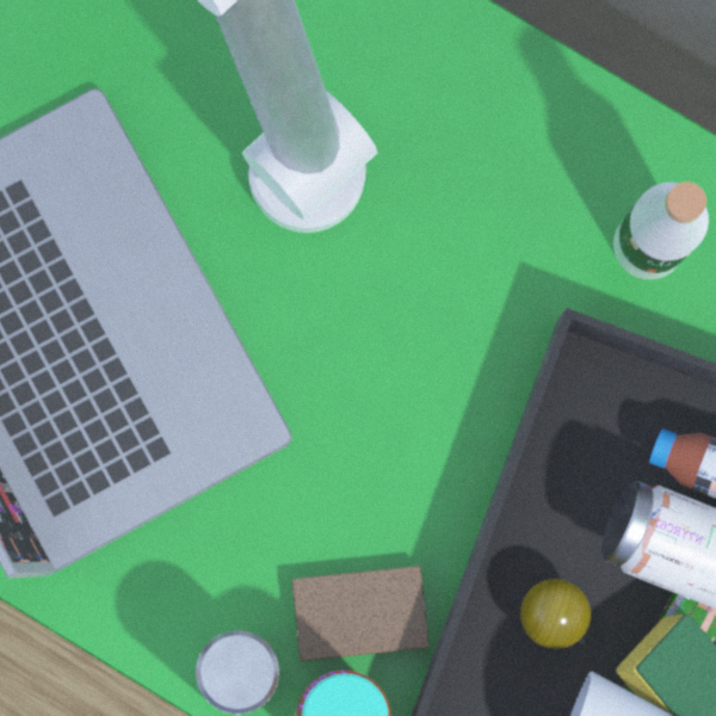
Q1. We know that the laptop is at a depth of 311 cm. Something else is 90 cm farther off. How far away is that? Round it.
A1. That comes to 401 cm.

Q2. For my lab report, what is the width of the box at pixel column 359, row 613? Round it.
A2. The width across the box at pixel column 359, row 613 works out to 8 cm.

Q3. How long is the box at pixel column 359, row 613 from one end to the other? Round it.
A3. The span of the box at pixel column 359, row 613 along its longest direction is 12 cm.

